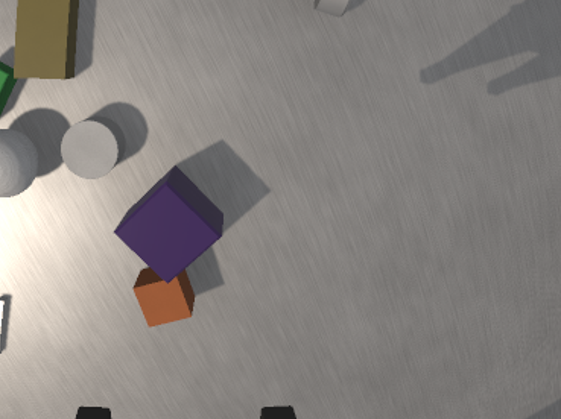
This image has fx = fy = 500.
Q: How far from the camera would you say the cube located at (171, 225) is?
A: 269 mm or so.
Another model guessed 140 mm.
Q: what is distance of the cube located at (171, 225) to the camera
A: Depth: 269 mm.
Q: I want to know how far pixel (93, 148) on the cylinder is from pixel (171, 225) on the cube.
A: Straight line: 66 mm.
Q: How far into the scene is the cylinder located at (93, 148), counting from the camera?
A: 274 mm.
